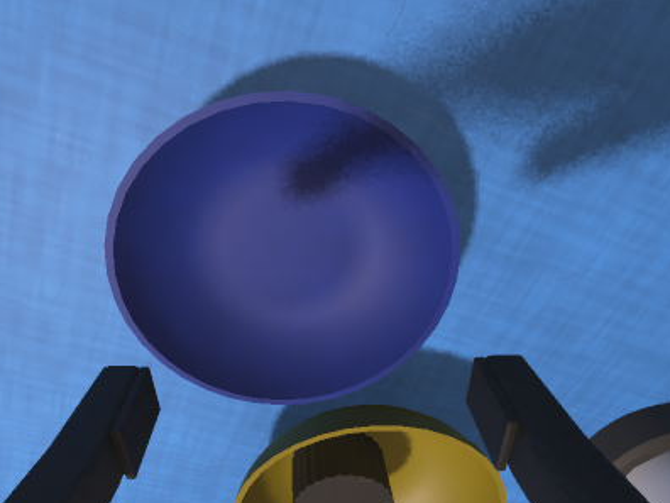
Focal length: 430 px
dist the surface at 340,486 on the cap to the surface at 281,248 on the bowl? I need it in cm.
12.3 cm
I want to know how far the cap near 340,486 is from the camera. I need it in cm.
21.1 cm
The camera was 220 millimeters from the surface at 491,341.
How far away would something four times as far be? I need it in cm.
88 cm
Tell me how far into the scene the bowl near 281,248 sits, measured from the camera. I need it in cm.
18 cm
